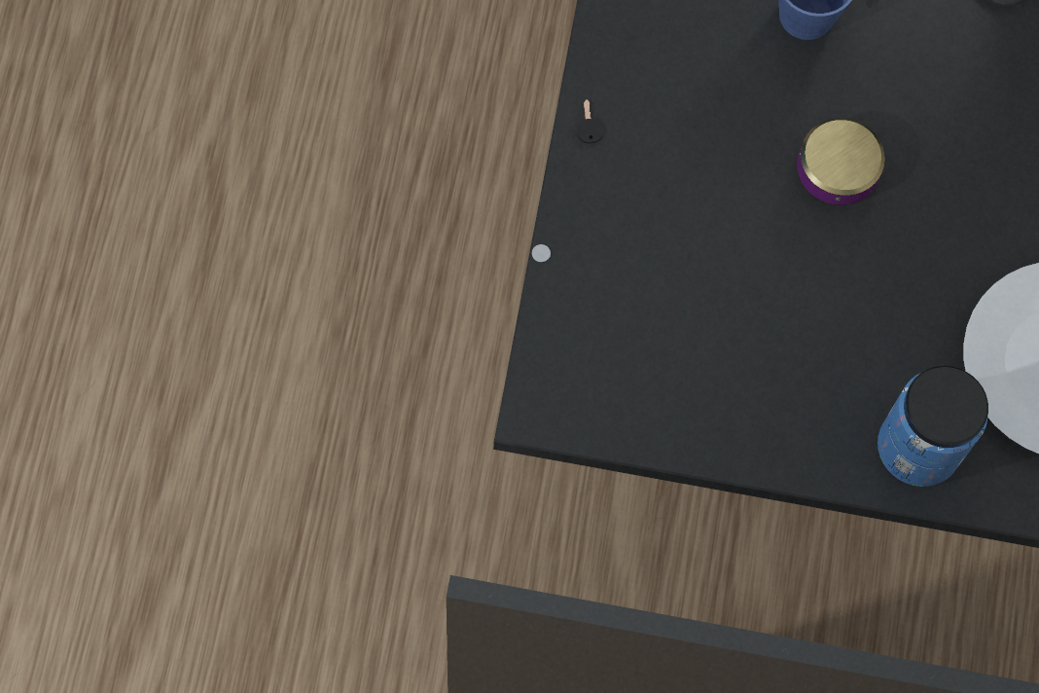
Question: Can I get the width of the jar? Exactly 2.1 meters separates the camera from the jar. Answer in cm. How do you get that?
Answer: Depth = 210.0 cm (from the question)
Opposite edges: (897, 399), (968, 452)
Size in the image = √((968 - 897)² + (452 - 399)²) = 89 px
Focal length ≈ 2330 px
Physical size = depth · size in the image / focal length = 210.0 · 89 / 2330 = 8.0 cm
